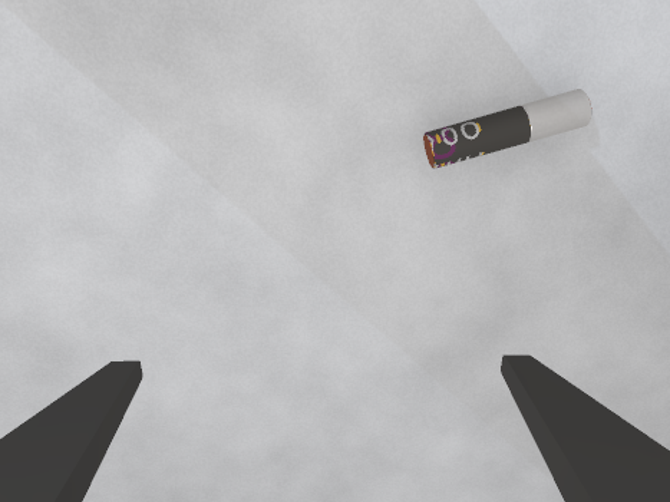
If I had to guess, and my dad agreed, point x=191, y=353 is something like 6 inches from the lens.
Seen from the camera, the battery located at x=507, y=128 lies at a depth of 5 inches.
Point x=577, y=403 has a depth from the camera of 3.5 inches.
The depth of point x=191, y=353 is 6.5 inches.
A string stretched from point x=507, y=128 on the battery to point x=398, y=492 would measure 5.9 inches.
